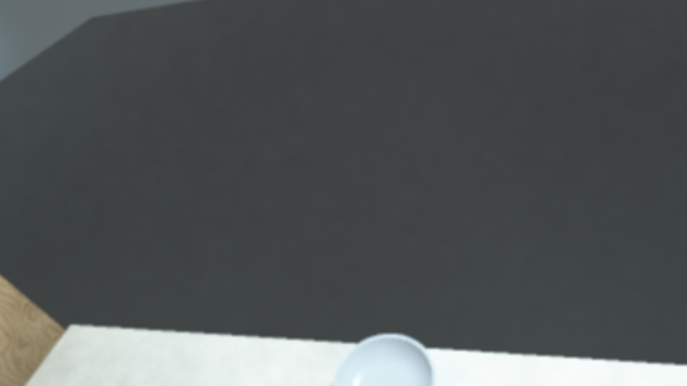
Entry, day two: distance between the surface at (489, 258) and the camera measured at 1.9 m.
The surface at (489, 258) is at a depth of 1.9 m.
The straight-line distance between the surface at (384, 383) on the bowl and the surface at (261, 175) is 2.411 m.
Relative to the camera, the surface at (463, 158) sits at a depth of 2.434 m.
